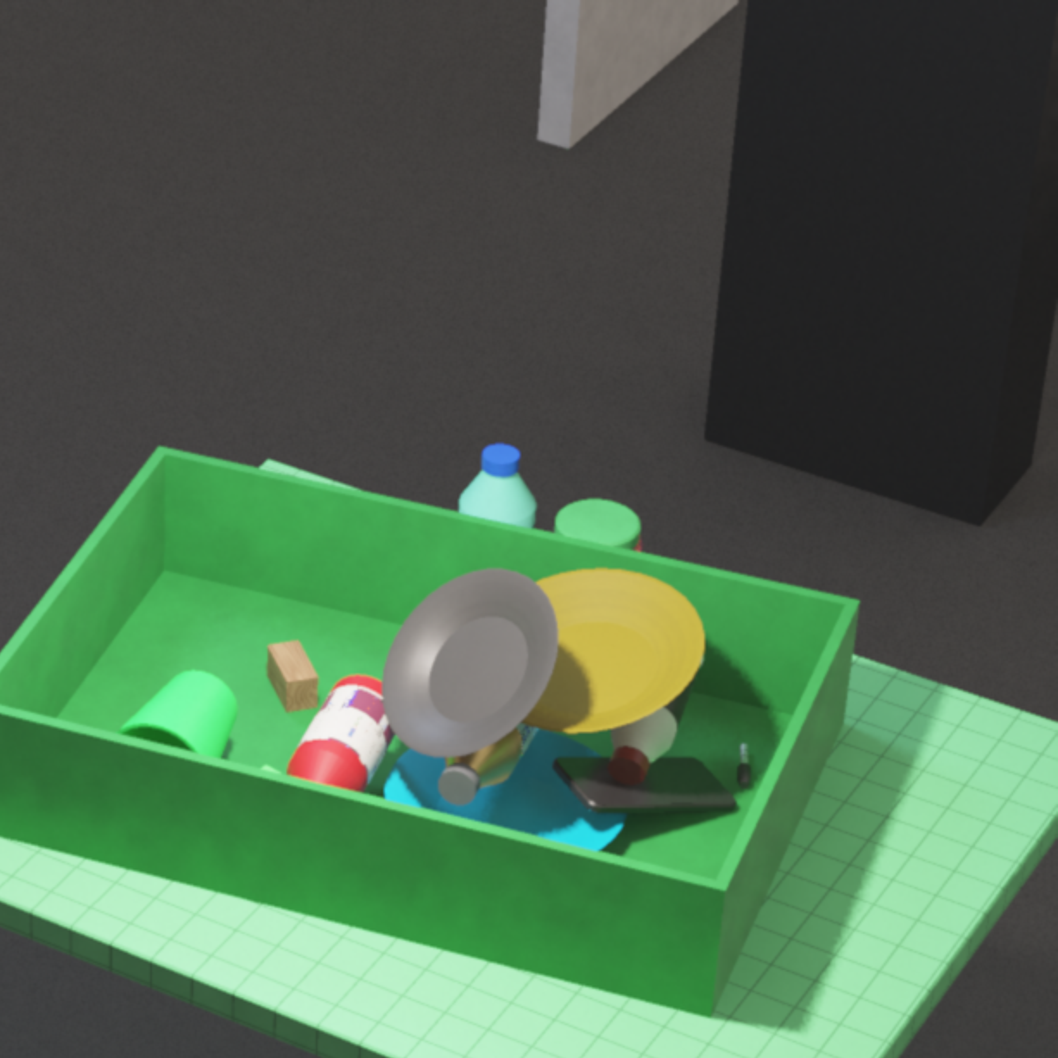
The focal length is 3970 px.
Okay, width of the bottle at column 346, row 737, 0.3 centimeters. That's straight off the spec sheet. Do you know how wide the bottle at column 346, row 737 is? That 0.3 centimeters doesn't fit this picture. I'd estimate 6 centimeters.
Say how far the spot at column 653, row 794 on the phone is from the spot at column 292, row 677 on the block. 32 centimeters
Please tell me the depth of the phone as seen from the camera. 309 centimeters
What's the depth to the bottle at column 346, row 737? 305 centimeters
